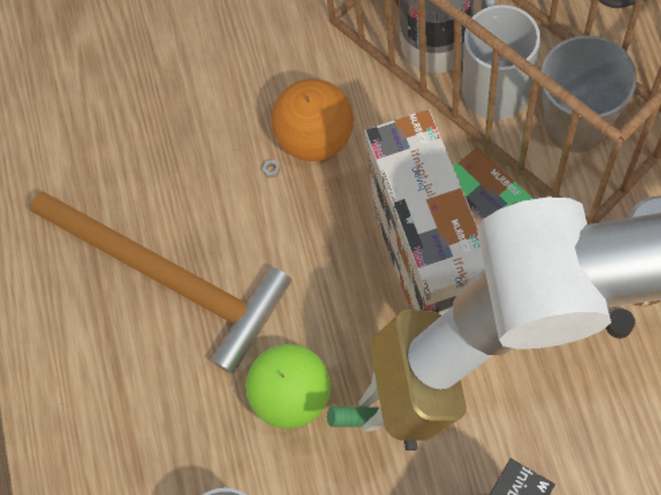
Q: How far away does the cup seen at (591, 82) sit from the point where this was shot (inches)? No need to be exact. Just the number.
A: 43
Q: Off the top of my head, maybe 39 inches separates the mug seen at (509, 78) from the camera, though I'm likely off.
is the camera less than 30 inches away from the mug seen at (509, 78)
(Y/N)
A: N
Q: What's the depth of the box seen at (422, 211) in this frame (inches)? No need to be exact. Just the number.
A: 35
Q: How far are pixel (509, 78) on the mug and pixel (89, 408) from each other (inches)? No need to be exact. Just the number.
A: 21
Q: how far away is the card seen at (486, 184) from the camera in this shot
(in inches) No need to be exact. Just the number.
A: 44
